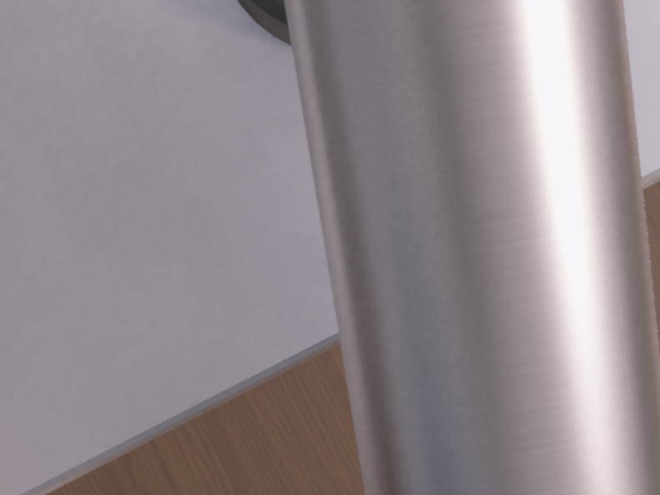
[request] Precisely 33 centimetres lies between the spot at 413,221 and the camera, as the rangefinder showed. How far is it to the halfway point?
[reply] It works out to 16.5 centimetres.
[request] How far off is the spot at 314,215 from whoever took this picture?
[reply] 72.2 centimetres.
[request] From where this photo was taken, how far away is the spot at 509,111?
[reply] 32.1 centimetres.
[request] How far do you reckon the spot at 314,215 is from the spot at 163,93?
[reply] I get 7.8 centimetres.
